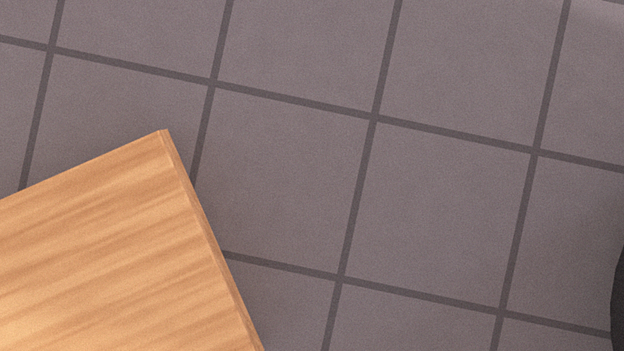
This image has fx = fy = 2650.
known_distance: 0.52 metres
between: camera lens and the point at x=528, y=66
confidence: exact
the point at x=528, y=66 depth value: 0.52 metres
